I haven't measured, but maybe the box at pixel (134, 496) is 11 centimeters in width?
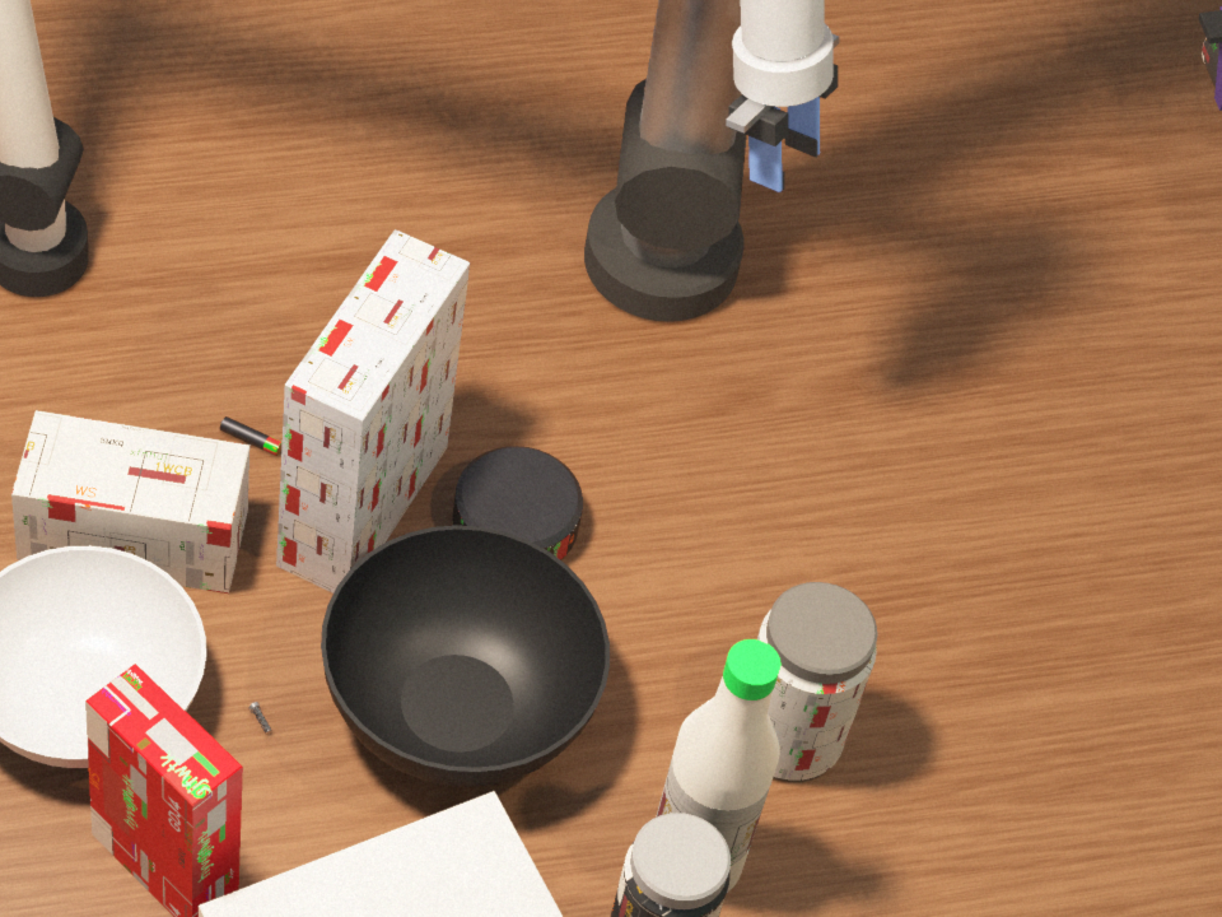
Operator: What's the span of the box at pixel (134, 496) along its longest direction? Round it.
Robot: 15 centimeters
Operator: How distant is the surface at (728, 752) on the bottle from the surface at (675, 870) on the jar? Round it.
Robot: 7 centimeters
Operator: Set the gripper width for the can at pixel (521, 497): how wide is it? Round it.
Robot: 8 centimeters
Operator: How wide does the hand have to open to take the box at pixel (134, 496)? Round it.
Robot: 8 centimeters
